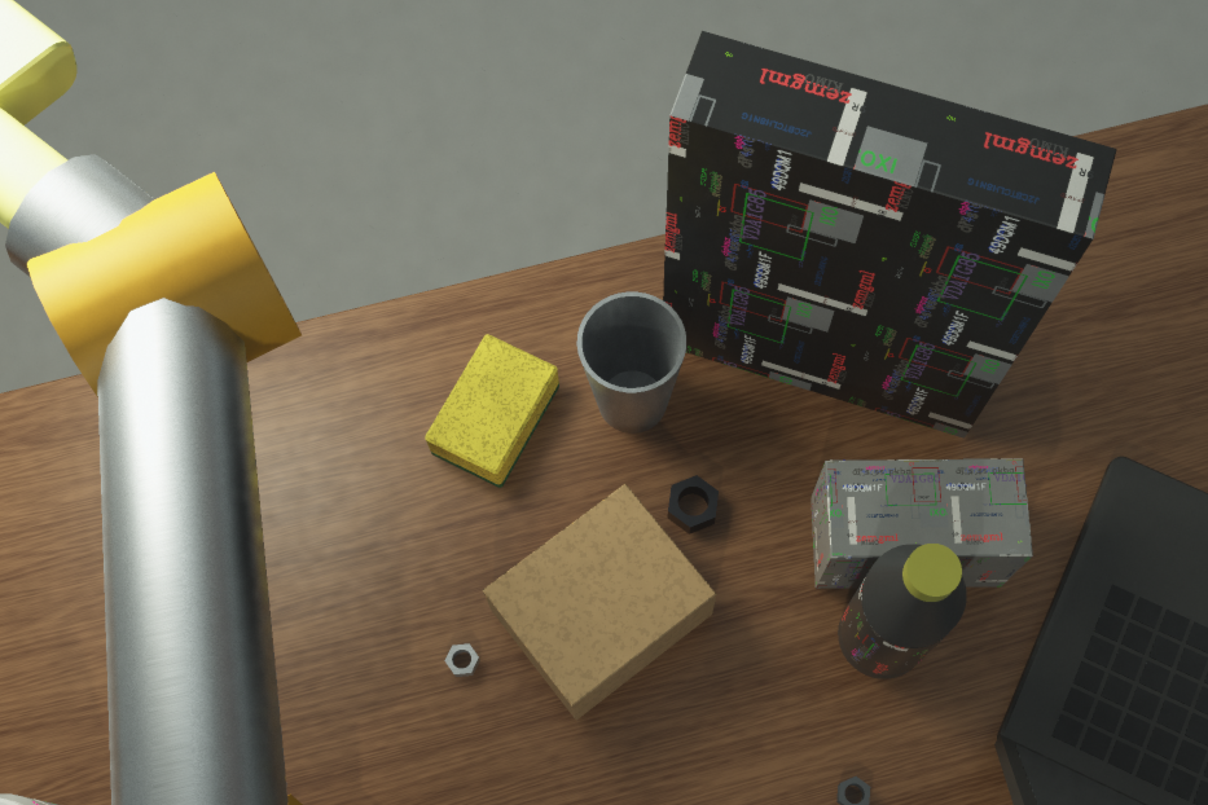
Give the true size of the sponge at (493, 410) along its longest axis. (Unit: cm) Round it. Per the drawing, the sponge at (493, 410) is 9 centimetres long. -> 9 centimetres
